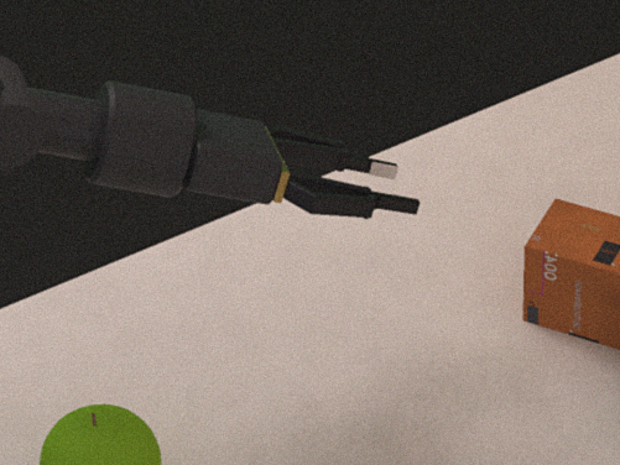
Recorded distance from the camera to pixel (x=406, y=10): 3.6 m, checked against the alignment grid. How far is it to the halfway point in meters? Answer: That comes to 1.8 m.
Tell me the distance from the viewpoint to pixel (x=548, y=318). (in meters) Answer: 1.8 m.
